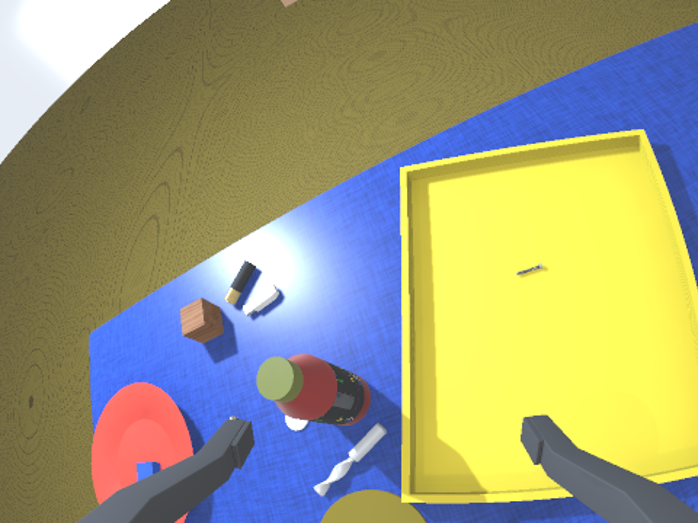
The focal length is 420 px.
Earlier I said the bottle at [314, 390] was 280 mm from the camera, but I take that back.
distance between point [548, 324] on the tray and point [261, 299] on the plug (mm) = 284
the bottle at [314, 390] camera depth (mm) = 284
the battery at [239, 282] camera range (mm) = 458
